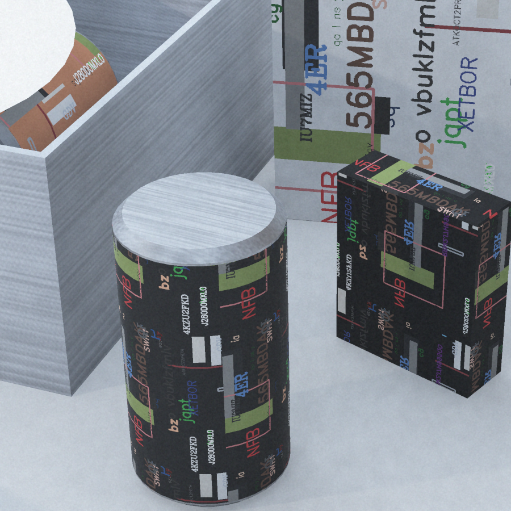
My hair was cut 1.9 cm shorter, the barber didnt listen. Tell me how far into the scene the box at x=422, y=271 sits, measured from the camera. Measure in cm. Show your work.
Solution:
Actual size ≈ 8.0 cm
Endpoints: (336, 267), (507, 280)
Size in pixels = sqrt((507 - 336)^2 + (280 - 267)^2) = 171 px
Focal length ≈ 1500 px
Distance from the camera = focal length * actual size / size in pixels = 1500 * 8.0 / 171 = 70.2 cm
